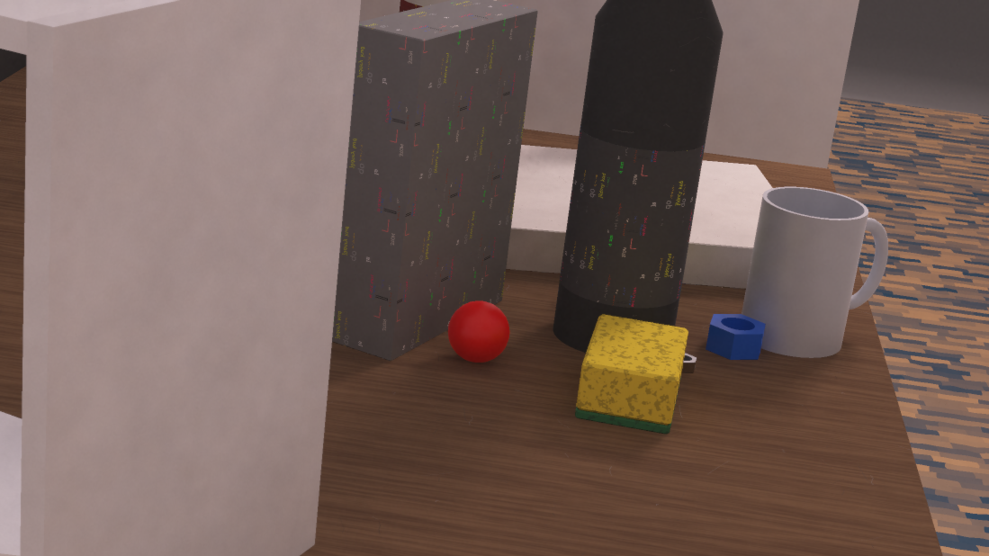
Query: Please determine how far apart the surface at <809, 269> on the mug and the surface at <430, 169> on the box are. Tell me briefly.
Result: Estimated: 293 millimetres.
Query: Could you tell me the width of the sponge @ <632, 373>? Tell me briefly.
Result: About 63 millimetres across.
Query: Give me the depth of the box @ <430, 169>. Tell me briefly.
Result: Depth: 1162 millimetres.
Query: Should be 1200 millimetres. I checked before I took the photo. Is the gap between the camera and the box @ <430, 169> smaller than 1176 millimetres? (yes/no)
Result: No.
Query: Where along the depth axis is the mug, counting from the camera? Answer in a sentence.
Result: That's 1286 millimetres.
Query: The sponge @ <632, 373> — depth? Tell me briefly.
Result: 1147 millimetres.
